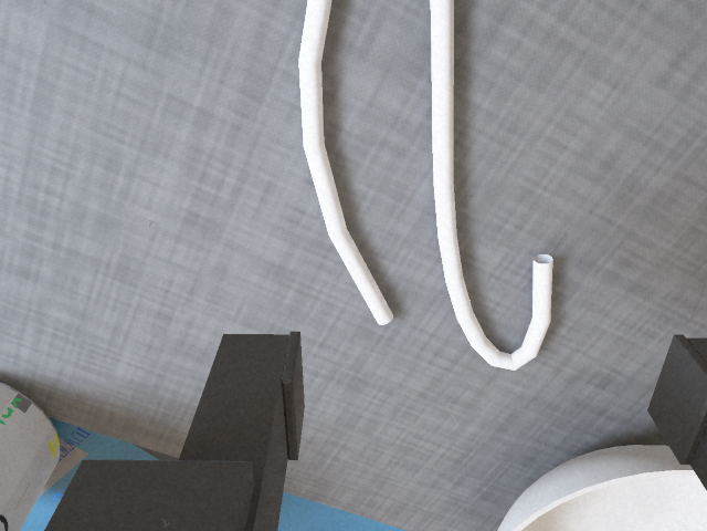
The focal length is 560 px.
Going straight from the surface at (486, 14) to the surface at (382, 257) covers 8.6 cm.
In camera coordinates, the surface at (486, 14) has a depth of 16.3 cm.
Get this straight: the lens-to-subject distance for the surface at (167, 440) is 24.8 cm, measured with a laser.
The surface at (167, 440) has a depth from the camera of 24.8 cm.
